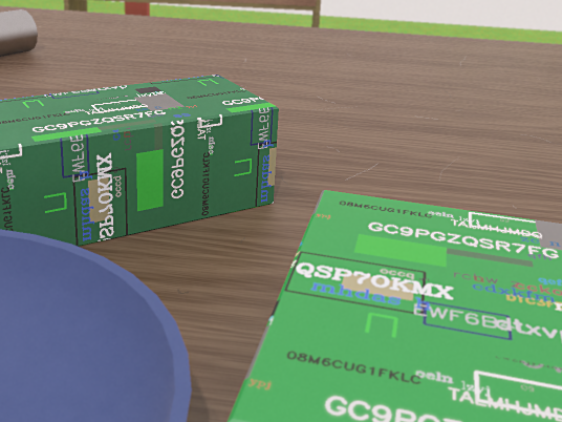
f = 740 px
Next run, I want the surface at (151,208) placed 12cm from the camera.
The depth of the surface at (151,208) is 26cm.
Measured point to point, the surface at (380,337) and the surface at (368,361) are 1cm apart.
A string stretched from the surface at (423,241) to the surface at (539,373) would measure 5cm.
